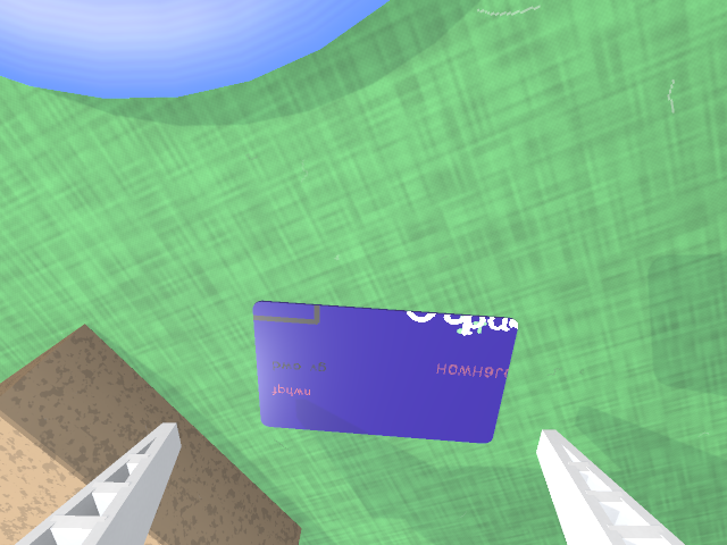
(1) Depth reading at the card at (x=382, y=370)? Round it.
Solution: approx. 15 cm
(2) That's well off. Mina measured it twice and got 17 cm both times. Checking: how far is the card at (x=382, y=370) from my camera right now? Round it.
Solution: 17 cm
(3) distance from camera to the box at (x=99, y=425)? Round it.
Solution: approx. 15 cm
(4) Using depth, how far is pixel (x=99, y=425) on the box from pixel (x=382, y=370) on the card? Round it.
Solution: approx. 10 cm
